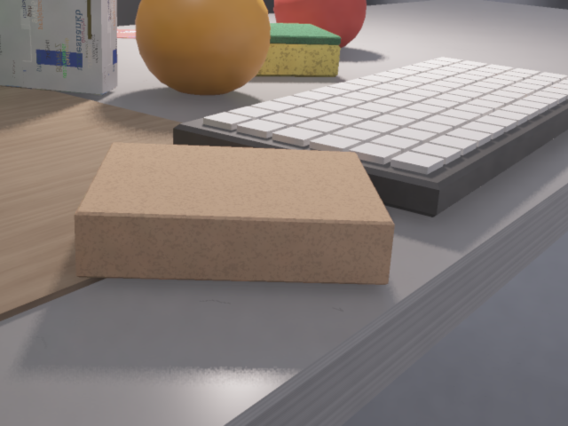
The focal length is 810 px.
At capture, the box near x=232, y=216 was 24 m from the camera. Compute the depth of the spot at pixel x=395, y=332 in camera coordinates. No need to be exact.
24 centimeters.

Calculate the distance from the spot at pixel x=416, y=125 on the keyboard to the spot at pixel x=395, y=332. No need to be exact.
16 centimeters.

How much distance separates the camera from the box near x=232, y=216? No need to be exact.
Roughly 24 centimeters. The 24 m figure must have the wrong number or unit.

